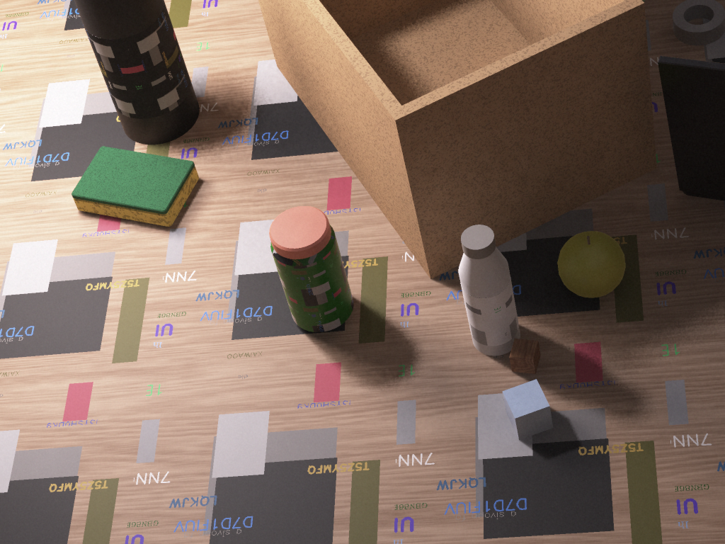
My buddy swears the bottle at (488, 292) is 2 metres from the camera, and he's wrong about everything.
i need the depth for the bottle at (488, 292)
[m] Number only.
1.63

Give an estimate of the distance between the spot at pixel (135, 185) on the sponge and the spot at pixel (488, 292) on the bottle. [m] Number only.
0.46

